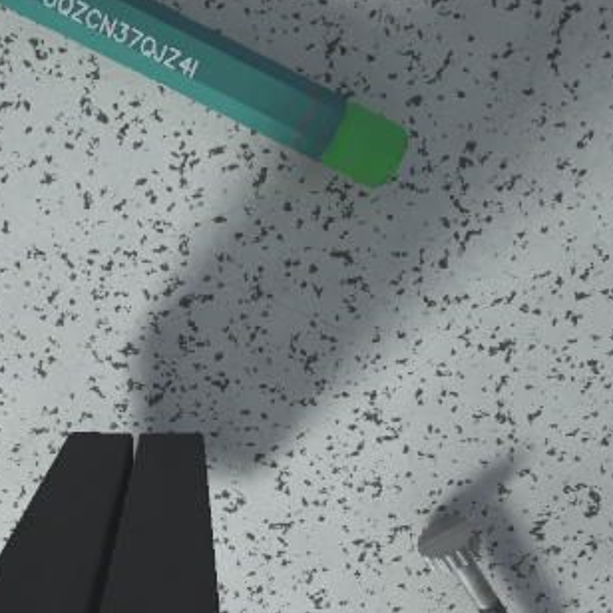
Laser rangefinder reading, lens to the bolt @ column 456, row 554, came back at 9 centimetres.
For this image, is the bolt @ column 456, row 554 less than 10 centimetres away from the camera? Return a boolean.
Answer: True
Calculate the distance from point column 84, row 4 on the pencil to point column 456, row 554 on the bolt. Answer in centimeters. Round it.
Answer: Approx. 8 centimetres
